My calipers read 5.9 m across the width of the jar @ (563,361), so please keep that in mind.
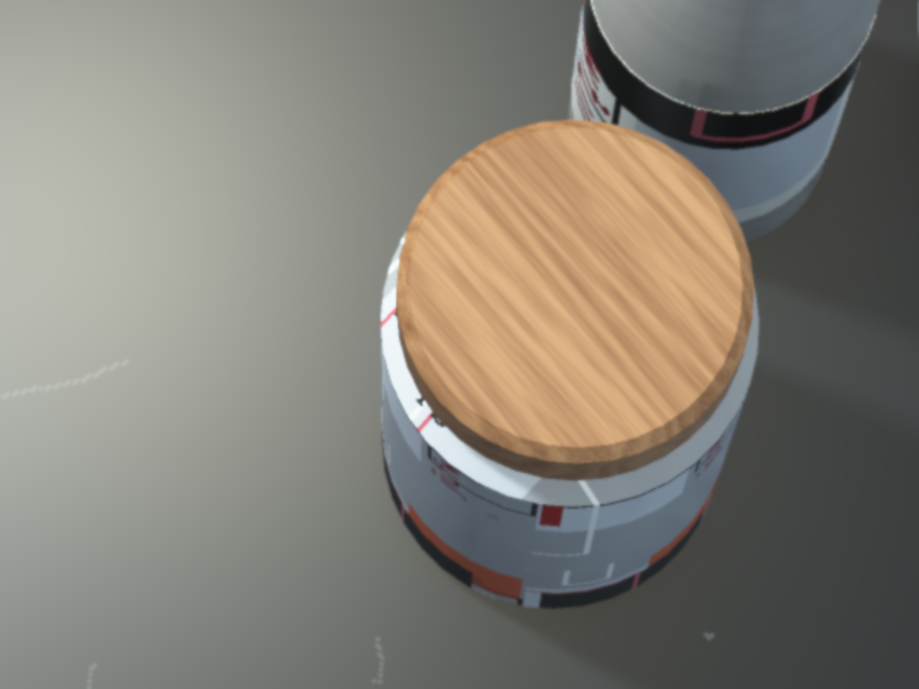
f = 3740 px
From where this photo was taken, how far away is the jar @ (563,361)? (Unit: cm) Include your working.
5.9 m can't be right, so I'll go by the picture.
True size: about 5.9 cm
Edge pixels: (381, 364), (754, 364)
Size in pixels = 754 - 381 = 373 px
Depth = focal length * true size / size in pixels = 3740 * 5.9 / 373 = 59.2 cm
